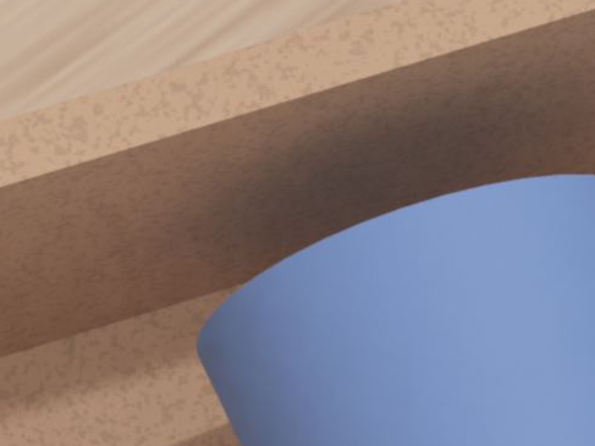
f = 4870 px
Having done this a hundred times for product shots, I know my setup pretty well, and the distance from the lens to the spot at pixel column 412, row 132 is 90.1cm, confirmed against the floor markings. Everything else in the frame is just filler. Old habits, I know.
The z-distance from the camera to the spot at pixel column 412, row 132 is 90.1cm.
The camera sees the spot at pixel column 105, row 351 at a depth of 94.9cm.
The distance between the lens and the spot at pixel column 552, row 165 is 94.3cm.
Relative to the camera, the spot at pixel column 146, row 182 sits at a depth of 88.3cm.
